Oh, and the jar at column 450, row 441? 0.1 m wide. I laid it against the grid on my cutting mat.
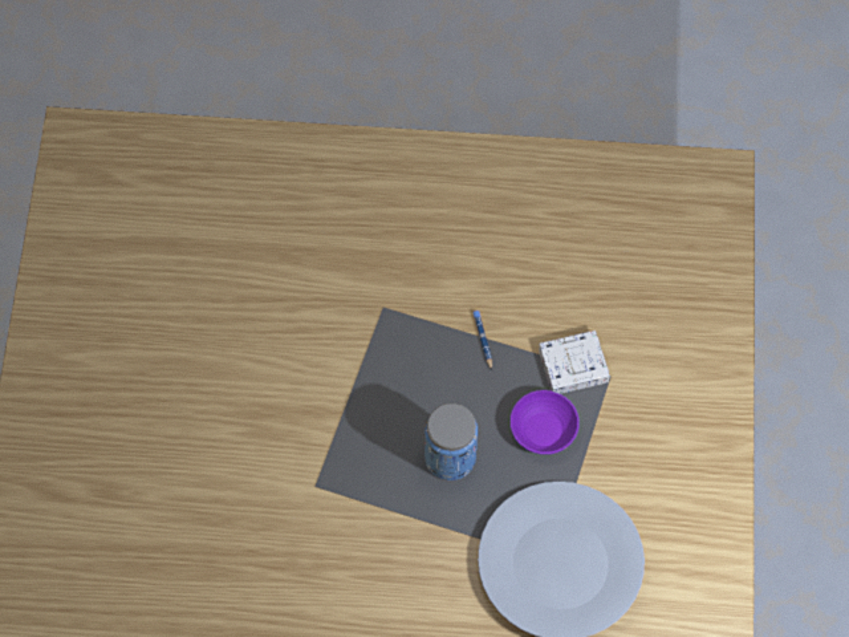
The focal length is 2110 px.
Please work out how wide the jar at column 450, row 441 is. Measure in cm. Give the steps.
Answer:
True size = 10.0 cm (from the question)
So the width is 10.0 cm.
